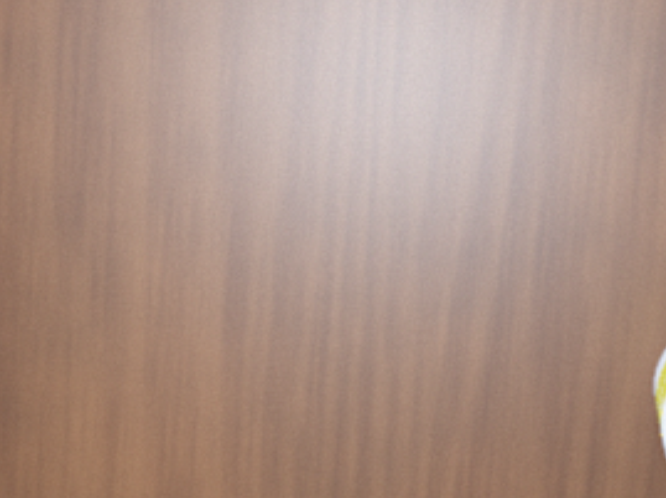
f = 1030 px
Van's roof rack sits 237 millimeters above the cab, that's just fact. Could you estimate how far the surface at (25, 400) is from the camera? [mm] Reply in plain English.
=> Maybe 410 millimeters.
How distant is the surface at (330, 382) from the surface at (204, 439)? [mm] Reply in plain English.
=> 53 millimeters or so.
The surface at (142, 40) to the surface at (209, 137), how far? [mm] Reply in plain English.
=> Estimated: 42 millimeters.
